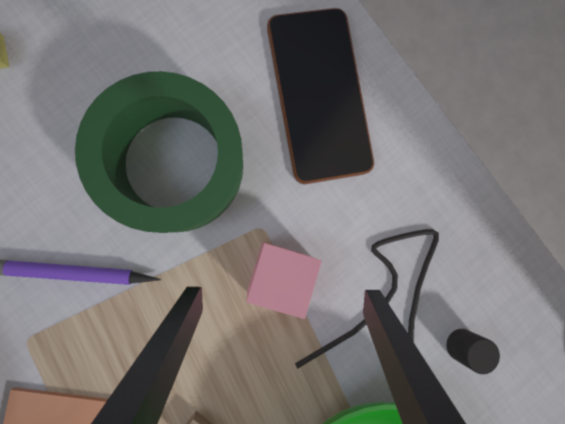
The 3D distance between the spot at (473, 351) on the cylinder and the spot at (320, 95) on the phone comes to 23cm.
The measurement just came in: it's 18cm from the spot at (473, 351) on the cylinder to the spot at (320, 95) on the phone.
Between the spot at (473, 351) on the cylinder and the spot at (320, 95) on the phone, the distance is 18cm.
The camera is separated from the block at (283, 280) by 20cm.
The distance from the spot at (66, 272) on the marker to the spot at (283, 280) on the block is 12cm.
